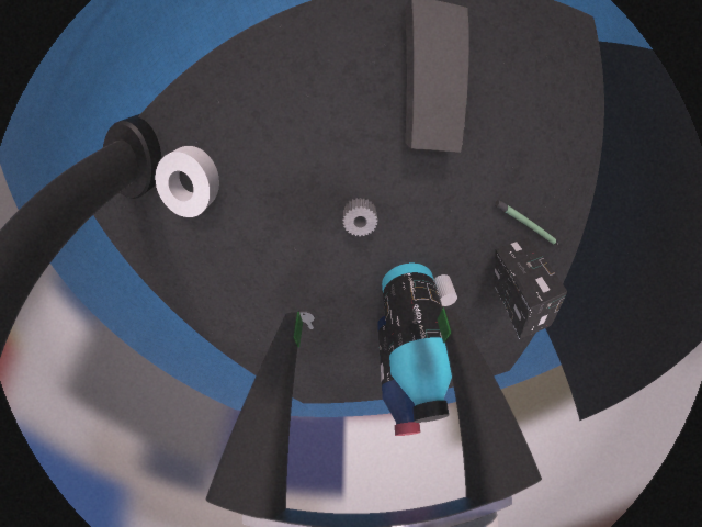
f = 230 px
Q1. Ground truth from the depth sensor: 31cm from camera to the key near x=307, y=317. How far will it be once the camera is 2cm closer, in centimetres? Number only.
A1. 29

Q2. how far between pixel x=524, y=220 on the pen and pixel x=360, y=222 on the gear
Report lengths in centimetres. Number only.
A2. 17.6

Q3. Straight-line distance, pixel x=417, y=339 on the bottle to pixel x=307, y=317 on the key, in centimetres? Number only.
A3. 17.6

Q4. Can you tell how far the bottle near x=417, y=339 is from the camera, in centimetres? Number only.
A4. 17.7

